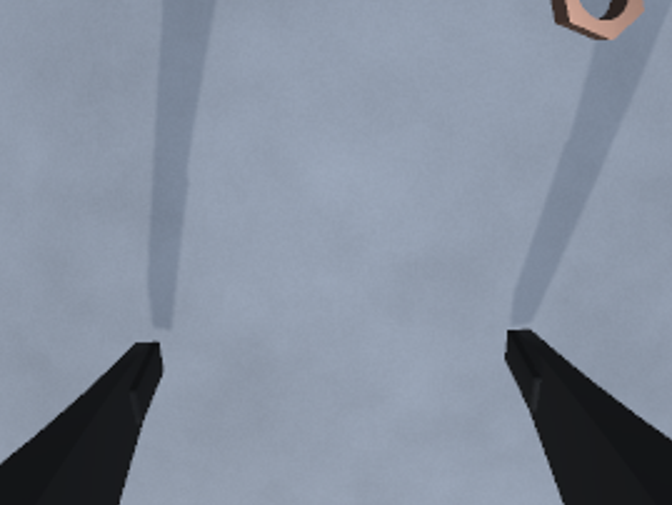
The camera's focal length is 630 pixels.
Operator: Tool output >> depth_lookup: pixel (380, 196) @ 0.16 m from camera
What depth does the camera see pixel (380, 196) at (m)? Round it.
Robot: 0.16 m
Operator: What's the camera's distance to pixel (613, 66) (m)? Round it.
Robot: 0.15 m
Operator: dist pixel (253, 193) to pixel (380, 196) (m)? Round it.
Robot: 0.03 m
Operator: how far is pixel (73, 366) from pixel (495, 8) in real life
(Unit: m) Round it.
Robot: 0.15 m
